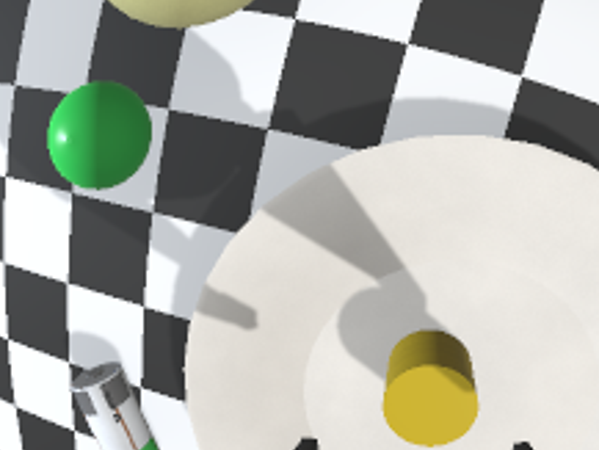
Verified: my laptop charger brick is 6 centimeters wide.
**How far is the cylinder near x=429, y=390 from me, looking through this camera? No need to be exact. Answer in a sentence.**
The range from the camera to the cylinder near x=429, y=390 is 17 centimeters.

